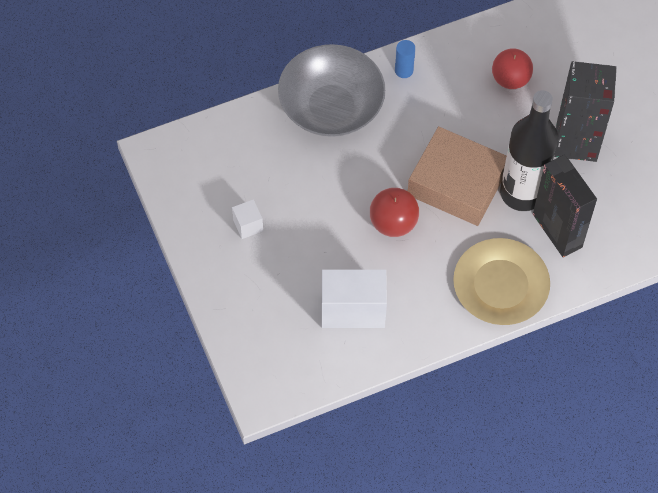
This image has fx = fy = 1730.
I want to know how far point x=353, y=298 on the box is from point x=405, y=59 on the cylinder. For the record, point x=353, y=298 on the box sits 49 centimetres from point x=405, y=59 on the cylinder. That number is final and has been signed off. According to the information above, 49 centimetres.
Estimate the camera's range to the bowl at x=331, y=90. Depth: 305 centimetres.
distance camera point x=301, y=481 343 centimetres from the camera.
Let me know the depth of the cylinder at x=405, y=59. The camera is 302 centimetres from the cylinder at x=405, y=59.
